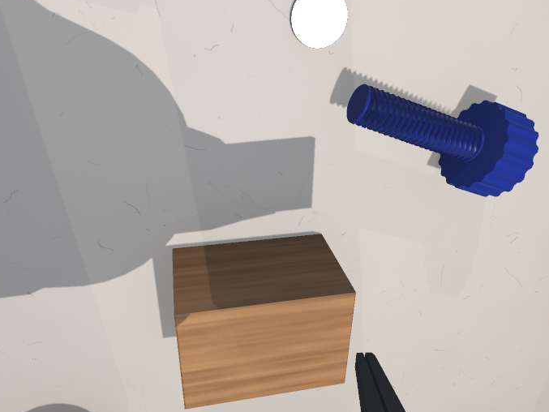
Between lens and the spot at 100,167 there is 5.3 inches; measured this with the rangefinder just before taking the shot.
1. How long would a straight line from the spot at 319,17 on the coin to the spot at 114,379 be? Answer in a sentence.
I get 5.8 inches.
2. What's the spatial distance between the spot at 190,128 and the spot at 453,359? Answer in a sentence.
It comes to 6.4 inches.
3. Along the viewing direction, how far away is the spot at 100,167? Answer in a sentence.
You said it's 5.3 inches.
